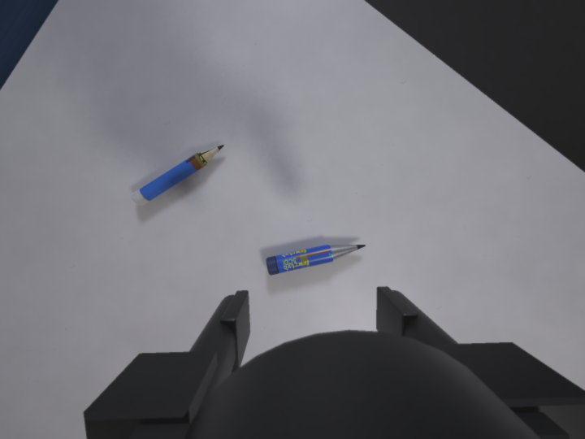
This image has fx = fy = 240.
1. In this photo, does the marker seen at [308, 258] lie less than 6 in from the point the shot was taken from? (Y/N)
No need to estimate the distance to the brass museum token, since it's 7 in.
N
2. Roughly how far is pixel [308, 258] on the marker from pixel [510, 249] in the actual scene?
8 in
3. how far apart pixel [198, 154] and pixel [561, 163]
13 in
